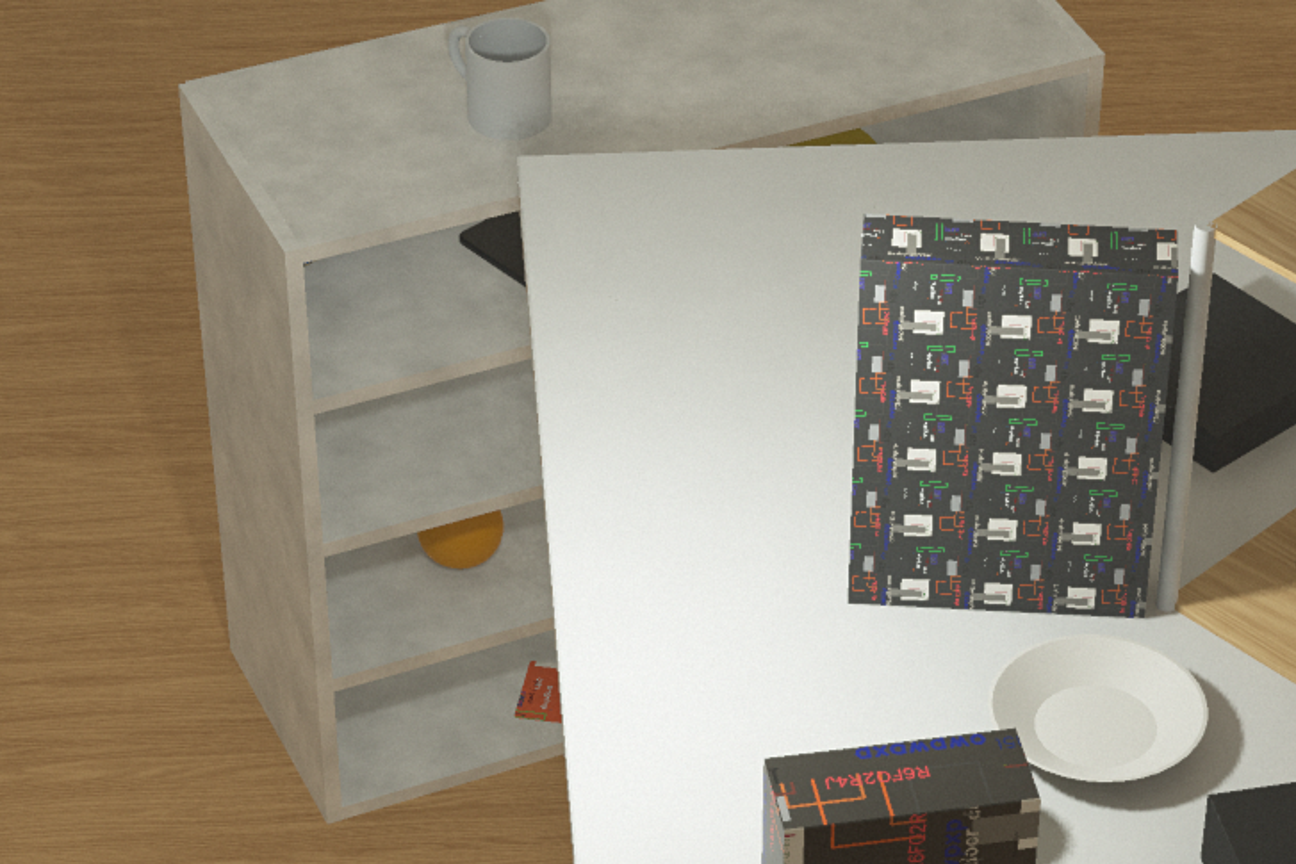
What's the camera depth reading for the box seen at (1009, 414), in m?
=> about 2.73 m
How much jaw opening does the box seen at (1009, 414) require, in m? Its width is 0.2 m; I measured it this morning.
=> 0.2 m
